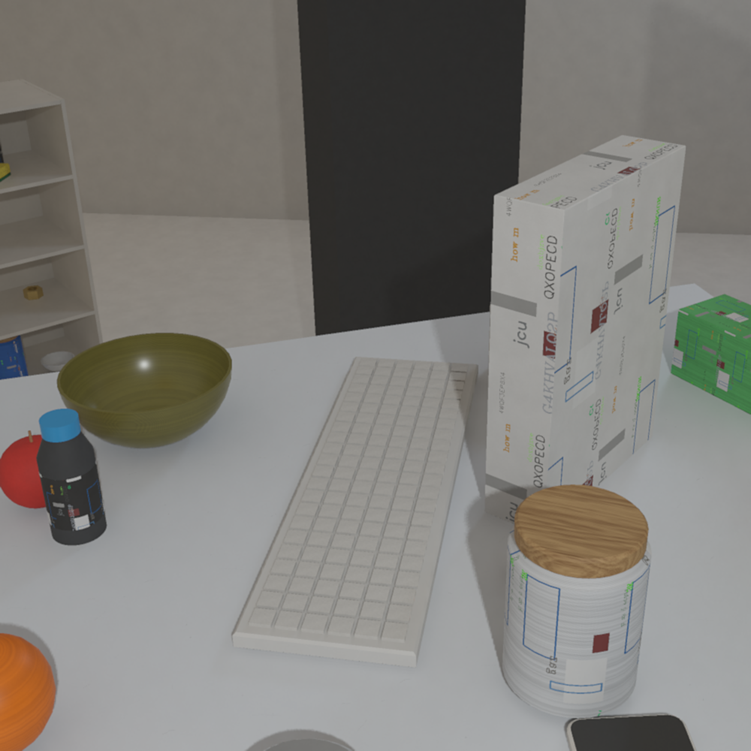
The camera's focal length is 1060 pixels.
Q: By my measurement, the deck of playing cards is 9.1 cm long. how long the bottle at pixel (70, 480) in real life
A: The true length of the bottle at pixel (70, 480), not its pixel size, is 11.3 cm.
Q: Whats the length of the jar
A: The true length of the jar, not its pixel size, is 14.7 cm.
